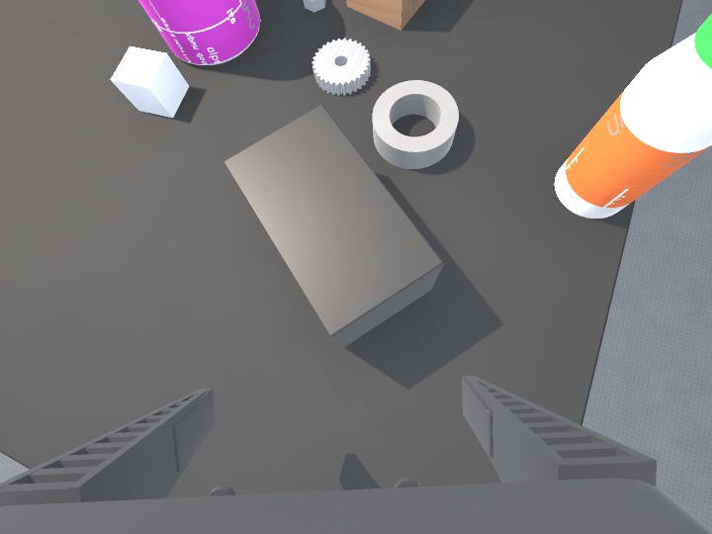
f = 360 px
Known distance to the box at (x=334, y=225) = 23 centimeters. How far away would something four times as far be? 92 centimeters
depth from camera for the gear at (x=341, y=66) 34.1 centimeters
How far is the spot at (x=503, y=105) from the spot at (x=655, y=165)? 14.7 centimeters
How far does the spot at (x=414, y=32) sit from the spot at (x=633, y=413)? 135.4 centimeters
